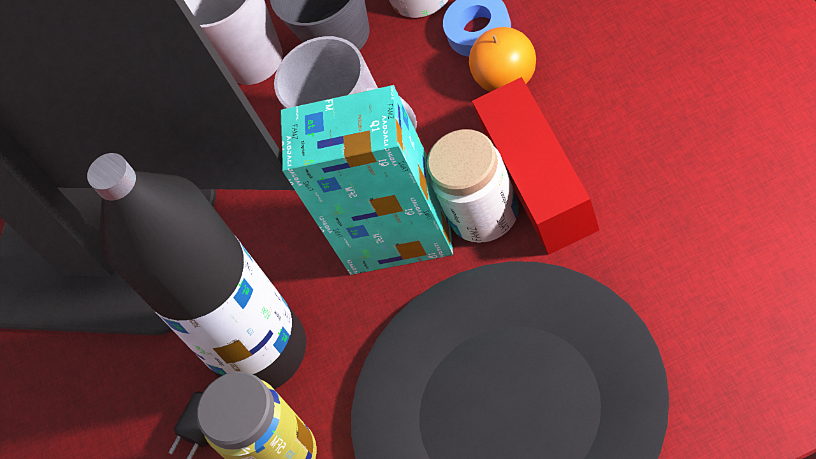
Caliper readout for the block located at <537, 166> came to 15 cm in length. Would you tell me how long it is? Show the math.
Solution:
Real size = 15.0 cm (your figure)
So the length is 15.0 cm.
